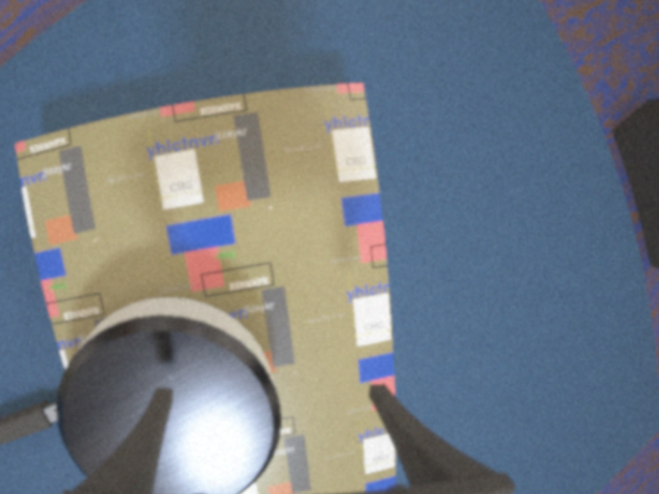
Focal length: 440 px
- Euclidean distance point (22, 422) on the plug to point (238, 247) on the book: 0.15 m
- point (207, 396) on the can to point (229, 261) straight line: 0.05 m
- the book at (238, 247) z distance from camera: 0.17 m
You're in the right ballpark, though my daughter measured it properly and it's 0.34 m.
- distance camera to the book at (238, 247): 0.34 m
